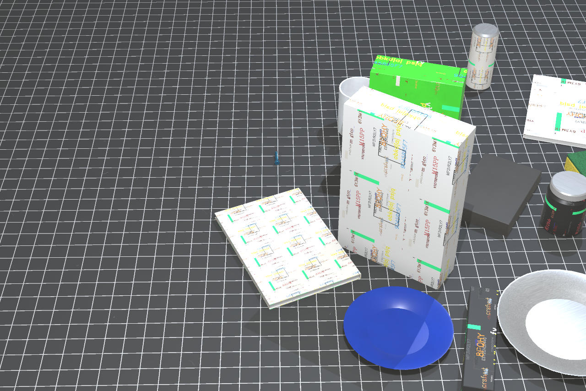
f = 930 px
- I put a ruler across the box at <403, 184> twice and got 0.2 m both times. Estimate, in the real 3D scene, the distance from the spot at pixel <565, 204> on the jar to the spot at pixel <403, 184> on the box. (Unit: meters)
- 0.32 m
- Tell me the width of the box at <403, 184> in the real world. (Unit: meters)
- 0.2 m
